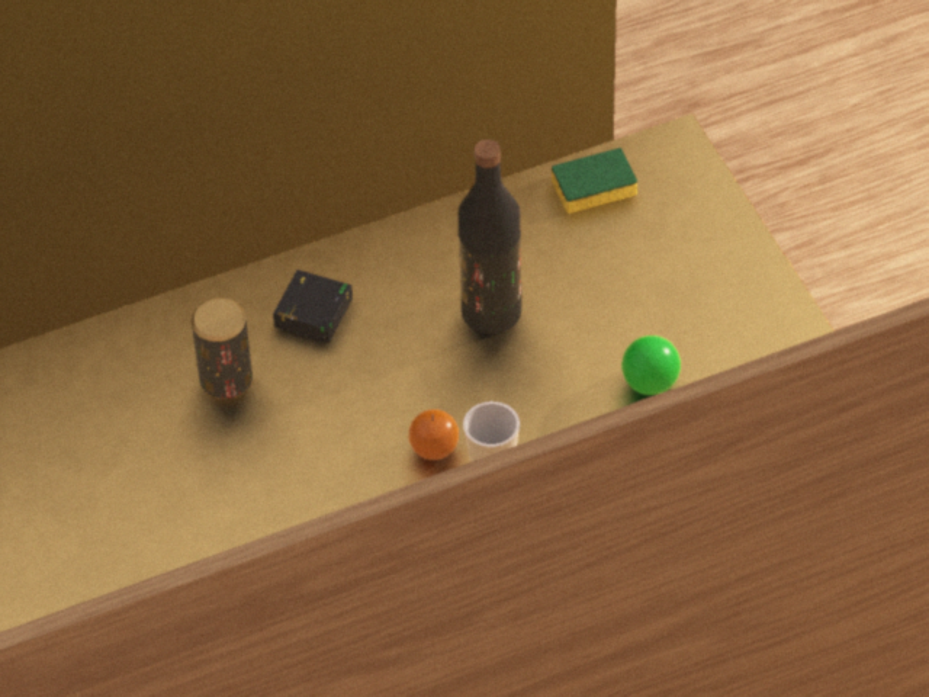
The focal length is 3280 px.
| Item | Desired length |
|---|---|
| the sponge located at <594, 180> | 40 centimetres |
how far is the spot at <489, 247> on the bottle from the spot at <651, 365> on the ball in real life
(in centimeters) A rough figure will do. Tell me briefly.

roughly 24 centimetres

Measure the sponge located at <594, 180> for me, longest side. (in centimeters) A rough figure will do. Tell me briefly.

Approximately 10 centimetres.

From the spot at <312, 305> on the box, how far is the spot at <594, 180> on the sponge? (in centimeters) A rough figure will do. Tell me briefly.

It's about 41 centimetres.

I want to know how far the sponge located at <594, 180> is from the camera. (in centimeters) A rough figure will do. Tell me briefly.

The sponge located at <594, 180> sits about 420 centimetres away.

